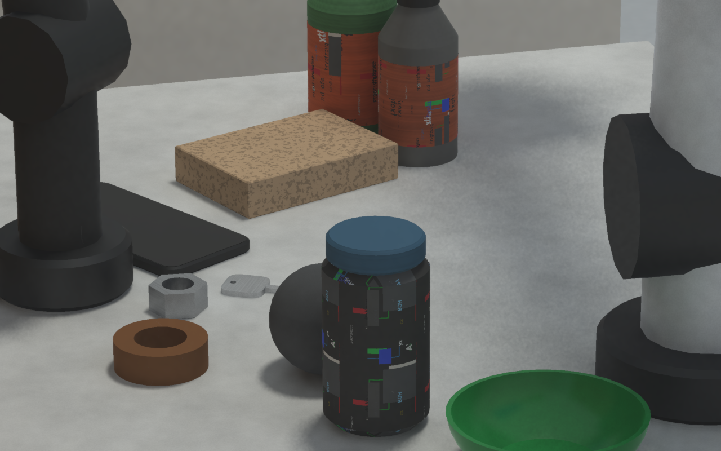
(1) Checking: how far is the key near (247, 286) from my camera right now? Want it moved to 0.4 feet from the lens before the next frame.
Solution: approximately 6.6 feet
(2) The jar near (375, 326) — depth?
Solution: approximately 5.9 feet
